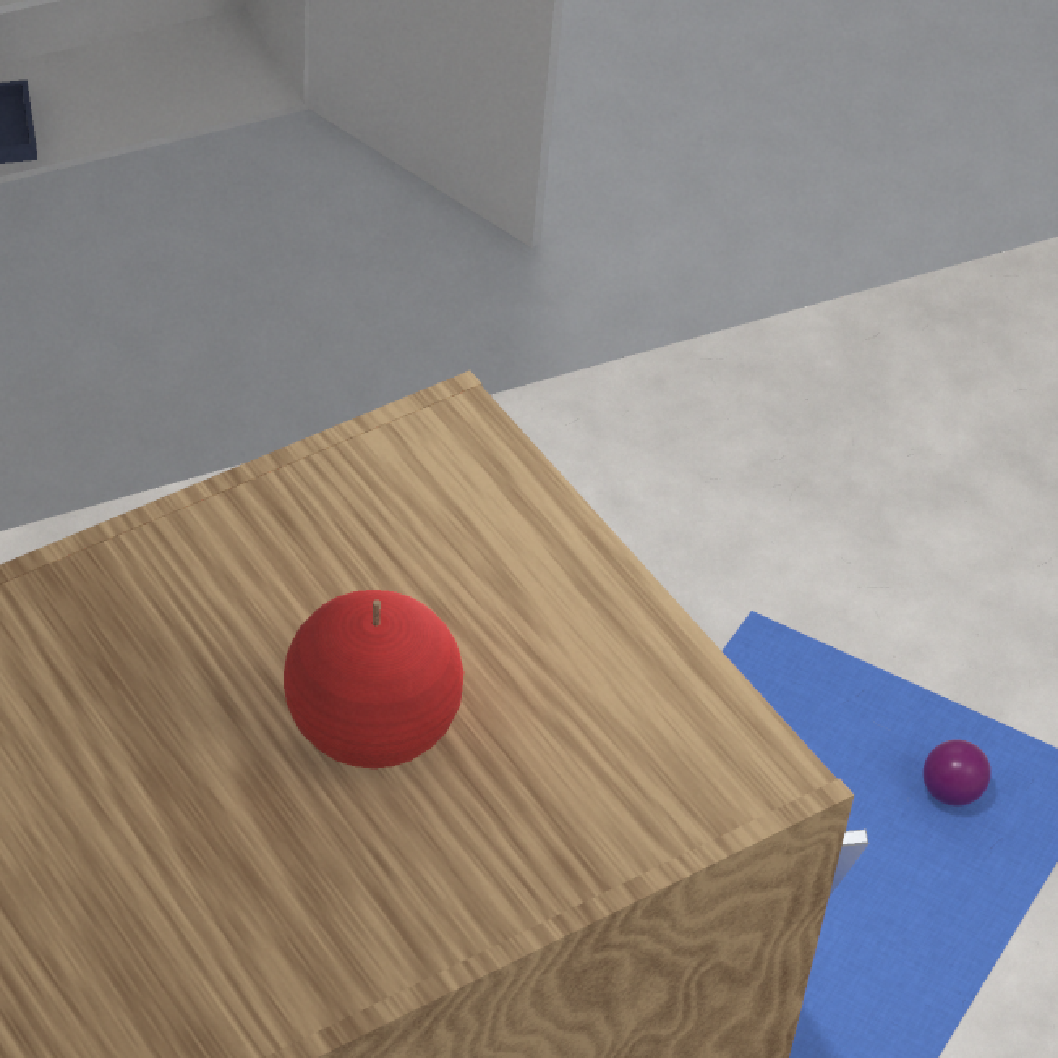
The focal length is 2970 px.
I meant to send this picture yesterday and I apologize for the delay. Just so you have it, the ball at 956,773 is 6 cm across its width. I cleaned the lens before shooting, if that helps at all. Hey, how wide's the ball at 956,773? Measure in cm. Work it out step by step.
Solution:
Physical size ≈ 6.0 cm (given)
No estimate is needed, so the answer is 6.0 cm.
